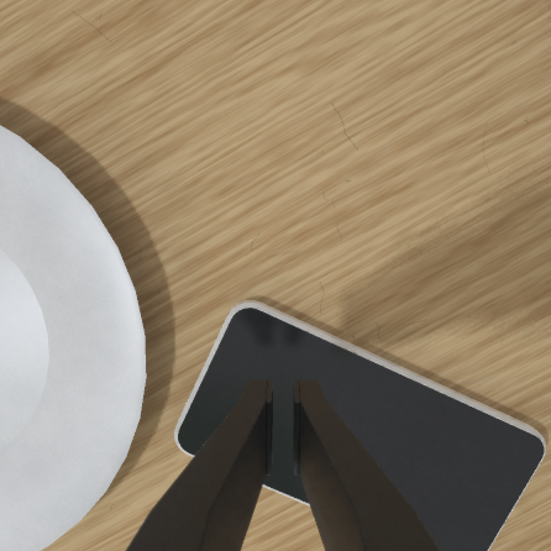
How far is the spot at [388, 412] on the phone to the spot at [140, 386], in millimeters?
Estimated: 108 millimetres.

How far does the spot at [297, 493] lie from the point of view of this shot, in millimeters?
It's about 218 millimetres away.

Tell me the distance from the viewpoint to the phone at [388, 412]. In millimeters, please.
Its depth is about 212 millimetres.

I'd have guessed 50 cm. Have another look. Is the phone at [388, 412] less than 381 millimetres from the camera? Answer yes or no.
yes

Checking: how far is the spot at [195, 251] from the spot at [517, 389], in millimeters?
About 160 millimetres, straight-line.

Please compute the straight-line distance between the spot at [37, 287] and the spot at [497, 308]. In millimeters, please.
Around 201 millimetres.

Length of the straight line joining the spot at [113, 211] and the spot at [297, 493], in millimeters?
Roughly 150 millimetres in a straight line.

